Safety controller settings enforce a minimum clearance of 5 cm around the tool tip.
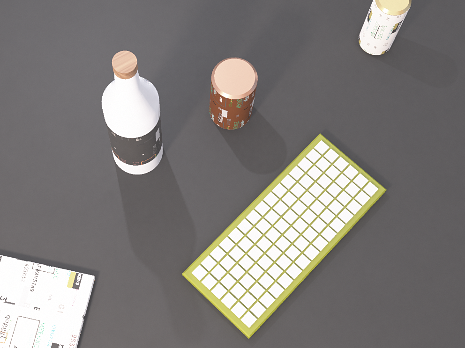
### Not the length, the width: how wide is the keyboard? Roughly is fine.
about 13 cm

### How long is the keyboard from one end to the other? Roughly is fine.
about 30 cm

